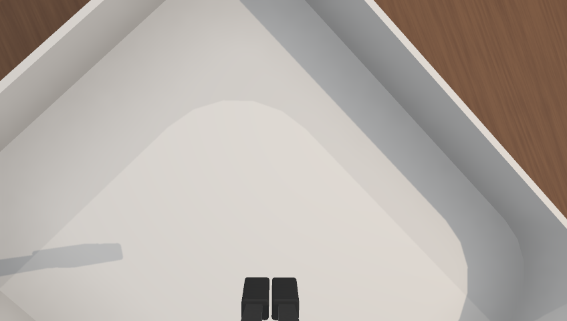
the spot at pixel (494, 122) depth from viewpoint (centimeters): 22.7
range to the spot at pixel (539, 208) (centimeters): 18.7
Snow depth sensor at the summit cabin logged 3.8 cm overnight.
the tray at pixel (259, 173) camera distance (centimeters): 20.3
